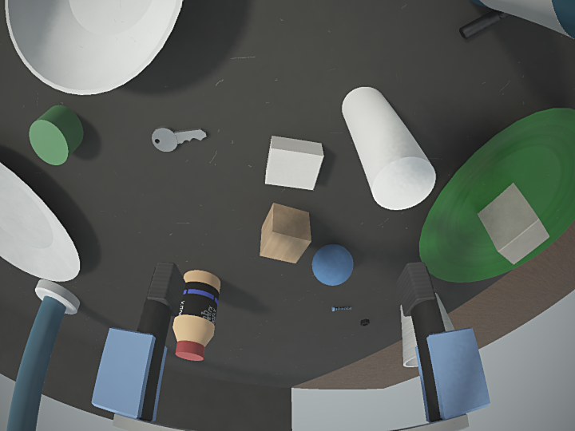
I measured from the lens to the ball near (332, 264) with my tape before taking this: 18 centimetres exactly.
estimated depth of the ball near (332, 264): 18 centimetres
